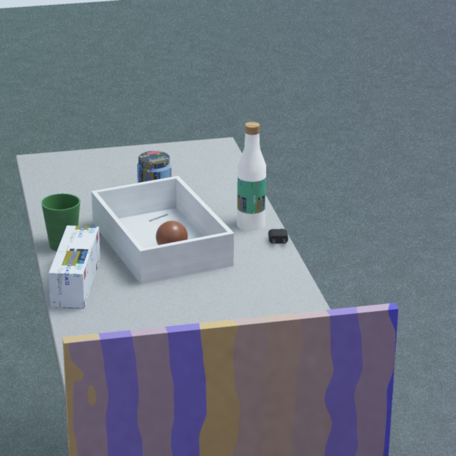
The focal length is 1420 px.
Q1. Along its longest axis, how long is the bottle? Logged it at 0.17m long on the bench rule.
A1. 0.17m.

